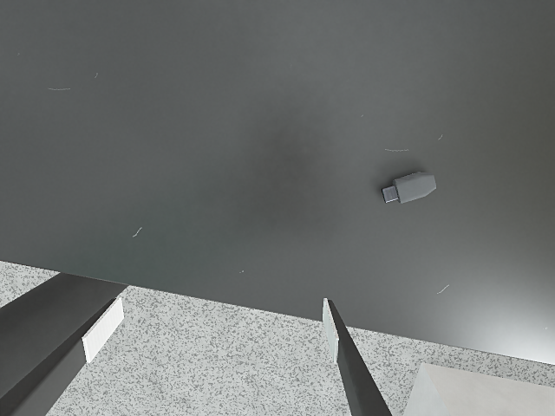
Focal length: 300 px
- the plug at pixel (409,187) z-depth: 15.6 cm
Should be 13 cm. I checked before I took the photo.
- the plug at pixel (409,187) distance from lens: 13 cm
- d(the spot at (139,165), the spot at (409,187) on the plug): 12.2 cm
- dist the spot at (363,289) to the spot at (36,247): 16.6 cm
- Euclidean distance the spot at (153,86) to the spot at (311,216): 9.1 cm
